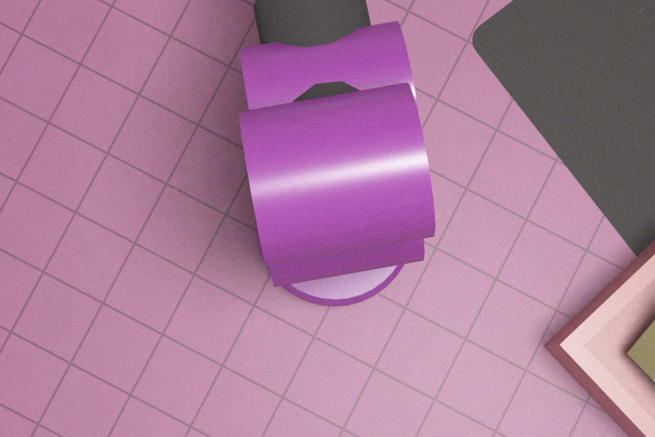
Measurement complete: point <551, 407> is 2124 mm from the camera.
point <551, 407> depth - 2124 mm
